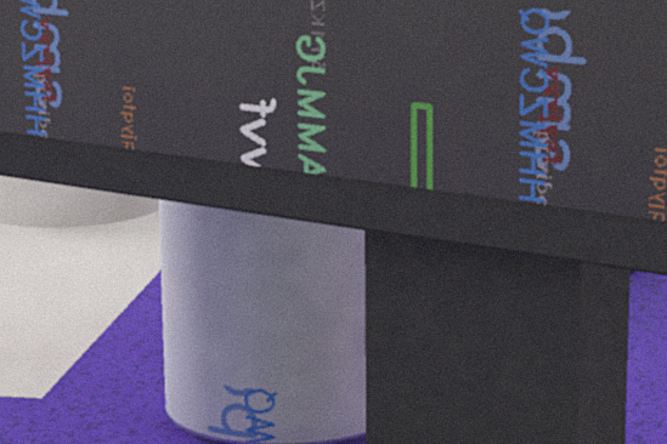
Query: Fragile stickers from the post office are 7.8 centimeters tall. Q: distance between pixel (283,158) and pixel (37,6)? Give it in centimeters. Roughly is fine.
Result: 8
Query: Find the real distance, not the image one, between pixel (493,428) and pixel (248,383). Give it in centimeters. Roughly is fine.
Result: 15
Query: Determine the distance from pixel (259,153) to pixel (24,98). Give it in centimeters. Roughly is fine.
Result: 7
